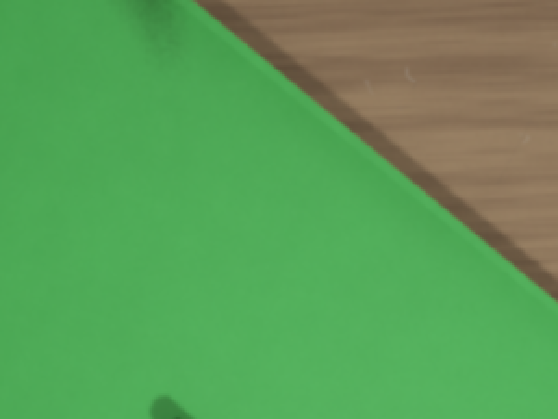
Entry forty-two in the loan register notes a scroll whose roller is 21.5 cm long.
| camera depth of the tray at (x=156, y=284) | 23.9 cm |
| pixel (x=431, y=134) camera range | 23.7 cm |
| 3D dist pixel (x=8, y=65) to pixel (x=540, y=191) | 17.5 cm |
